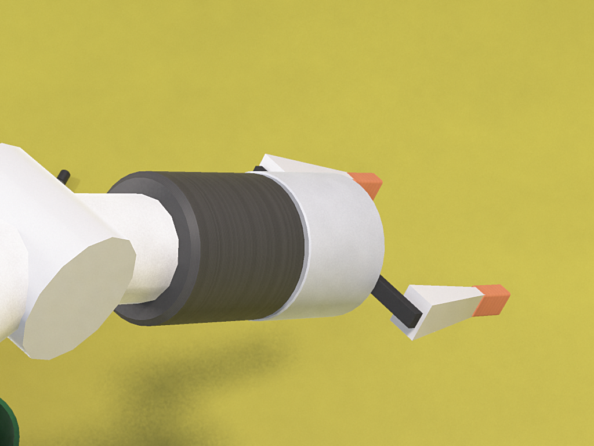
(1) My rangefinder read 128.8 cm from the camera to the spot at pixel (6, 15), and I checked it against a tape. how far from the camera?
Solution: 128.8 cm
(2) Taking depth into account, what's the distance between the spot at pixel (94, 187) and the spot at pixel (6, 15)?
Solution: 14.5 cm
